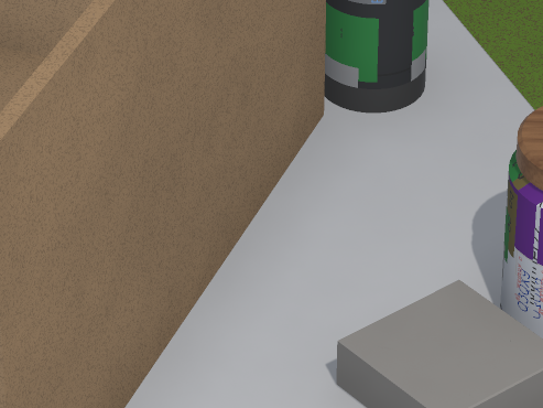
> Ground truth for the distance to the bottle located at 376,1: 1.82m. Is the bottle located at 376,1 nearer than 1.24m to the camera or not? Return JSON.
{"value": false}
